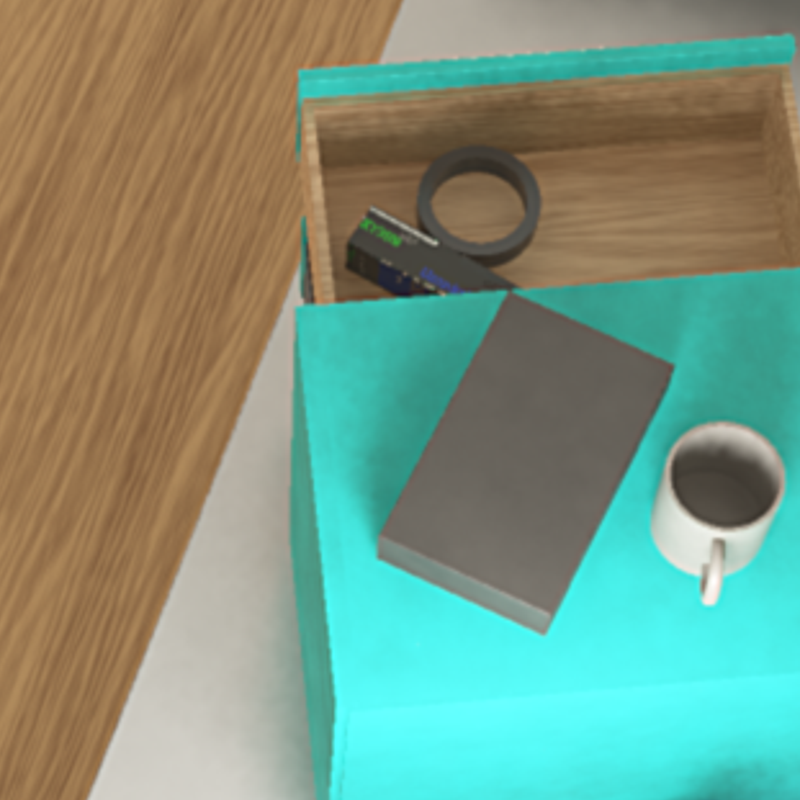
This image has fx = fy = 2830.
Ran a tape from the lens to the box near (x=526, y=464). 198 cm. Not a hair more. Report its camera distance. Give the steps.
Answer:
Distance from the camera = 198.0 cm, as given
No estimate is needed, so the answer is 198.0 cm.
